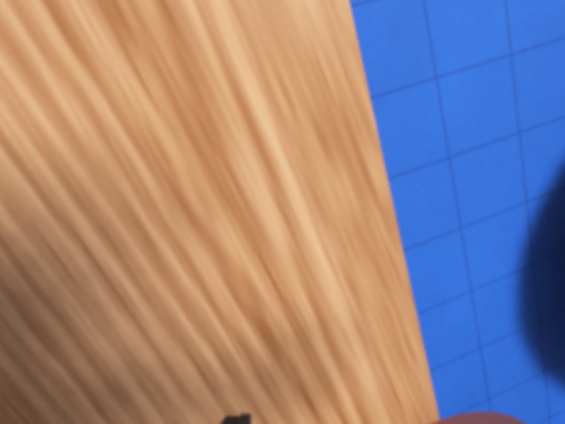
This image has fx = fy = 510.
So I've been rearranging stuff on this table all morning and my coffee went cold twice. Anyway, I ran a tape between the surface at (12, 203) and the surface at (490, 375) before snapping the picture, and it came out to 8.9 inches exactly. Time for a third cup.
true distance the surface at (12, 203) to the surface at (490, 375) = 8.9 inches
